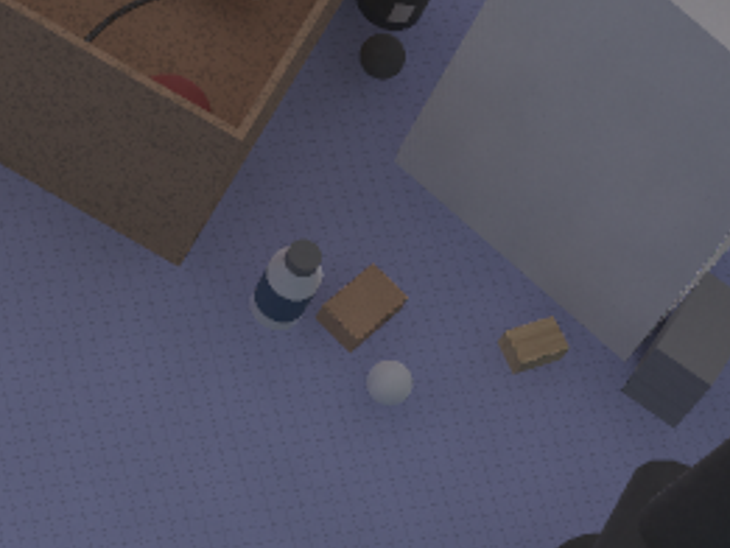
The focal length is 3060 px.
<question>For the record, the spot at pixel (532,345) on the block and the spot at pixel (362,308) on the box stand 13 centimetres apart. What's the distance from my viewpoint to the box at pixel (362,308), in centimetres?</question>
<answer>220</answer>
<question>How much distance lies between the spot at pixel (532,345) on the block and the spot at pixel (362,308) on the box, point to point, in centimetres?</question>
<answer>13</answer>
